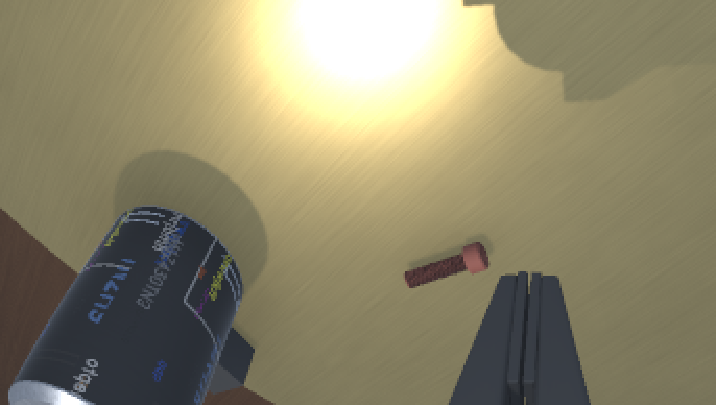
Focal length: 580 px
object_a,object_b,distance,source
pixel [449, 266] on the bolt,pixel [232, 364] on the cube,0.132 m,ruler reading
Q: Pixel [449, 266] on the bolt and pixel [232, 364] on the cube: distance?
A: 0.132 m
